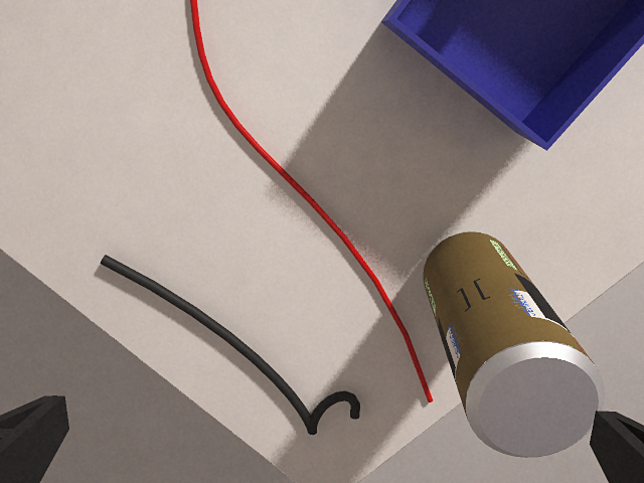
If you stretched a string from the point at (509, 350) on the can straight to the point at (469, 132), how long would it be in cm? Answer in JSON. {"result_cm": 14.4}
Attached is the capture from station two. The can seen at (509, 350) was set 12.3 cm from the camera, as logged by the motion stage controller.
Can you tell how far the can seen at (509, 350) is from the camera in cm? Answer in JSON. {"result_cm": 12.3}
